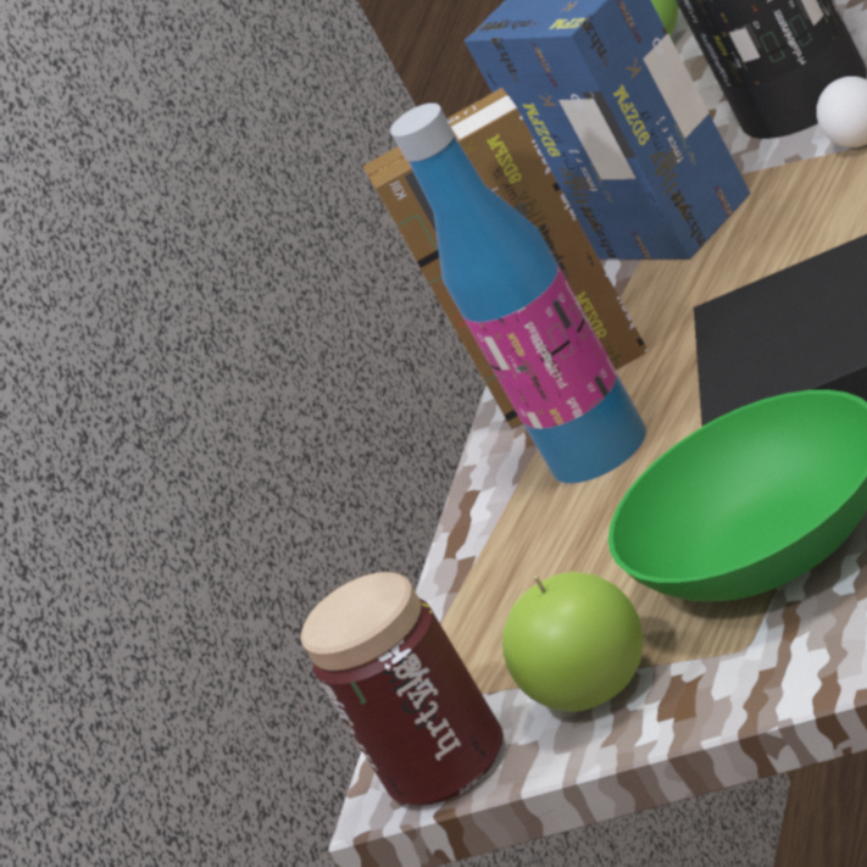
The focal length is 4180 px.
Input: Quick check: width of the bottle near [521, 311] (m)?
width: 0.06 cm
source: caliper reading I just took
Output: About 0.06 meters, going by the photo. Is 0.06 cm a typo?
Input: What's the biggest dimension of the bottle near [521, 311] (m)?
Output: ~0.24 meters
